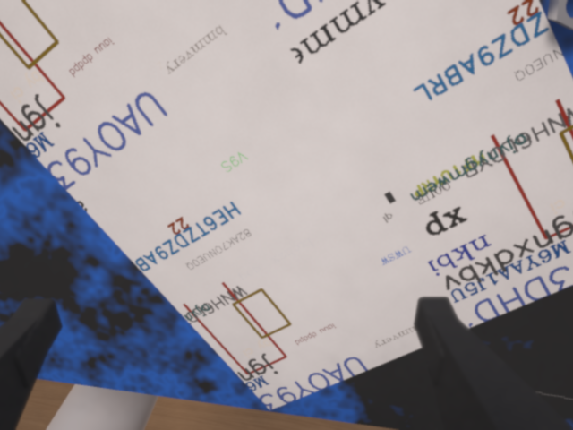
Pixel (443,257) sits 224 millimeters from the camera.
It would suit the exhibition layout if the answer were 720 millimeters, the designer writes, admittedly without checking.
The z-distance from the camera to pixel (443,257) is 224 millimeters.
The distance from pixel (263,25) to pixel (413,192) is 94 millimeters.
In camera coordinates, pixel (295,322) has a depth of 250 millimeters.
